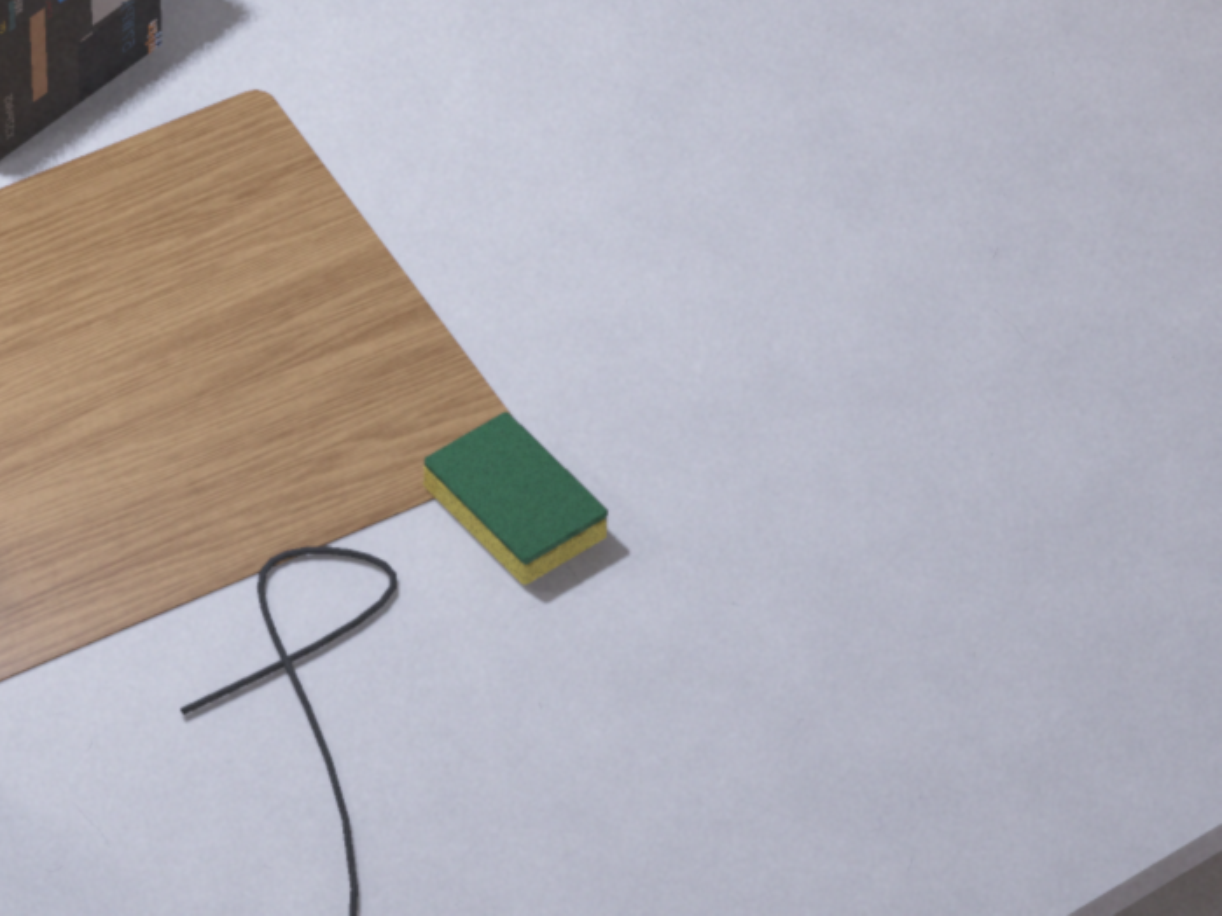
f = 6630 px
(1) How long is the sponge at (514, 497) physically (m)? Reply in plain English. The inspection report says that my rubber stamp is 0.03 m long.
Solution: The true length of the sponge at (514, 497), not its pixel size, is 0.11 m.
